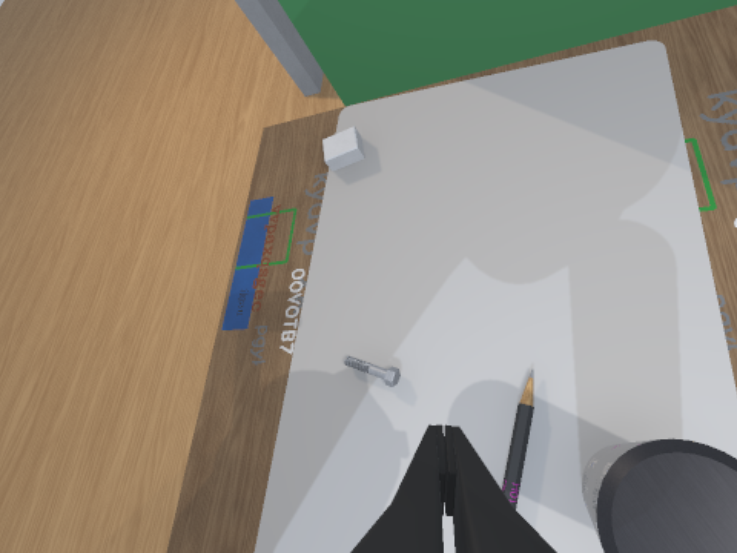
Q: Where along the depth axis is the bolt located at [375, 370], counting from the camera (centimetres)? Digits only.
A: 30.5
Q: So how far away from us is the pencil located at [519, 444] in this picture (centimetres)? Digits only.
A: 24.4
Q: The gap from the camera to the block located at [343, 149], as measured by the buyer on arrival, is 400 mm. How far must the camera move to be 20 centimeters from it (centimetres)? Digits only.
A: 20
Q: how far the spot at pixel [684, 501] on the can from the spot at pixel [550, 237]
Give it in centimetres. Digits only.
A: 21.3
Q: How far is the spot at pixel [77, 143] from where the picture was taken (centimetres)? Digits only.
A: 242
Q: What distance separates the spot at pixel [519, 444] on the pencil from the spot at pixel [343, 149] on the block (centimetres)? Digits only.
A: 30.3
